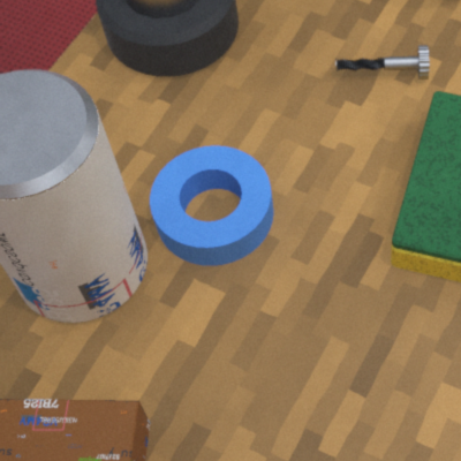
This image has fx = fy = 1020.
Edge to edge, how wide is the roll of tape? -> about 2.4in
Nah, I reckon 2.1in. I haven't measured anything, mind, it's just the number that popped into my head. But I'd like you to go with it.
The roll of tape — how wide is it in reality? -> about 2.4in
